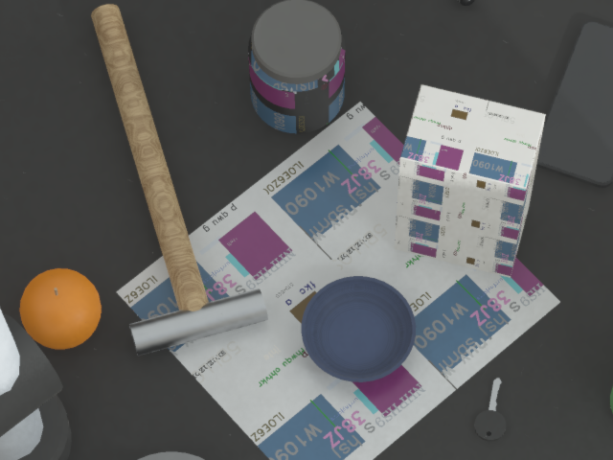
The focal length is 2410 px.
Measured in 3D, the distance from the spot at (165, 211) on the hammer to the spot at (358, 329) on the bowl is 0.19 m.
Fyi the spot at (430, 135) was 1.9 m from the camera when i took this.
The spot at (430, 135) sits 1.9 m from the camera.
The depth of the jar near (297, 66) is 2.01 m.
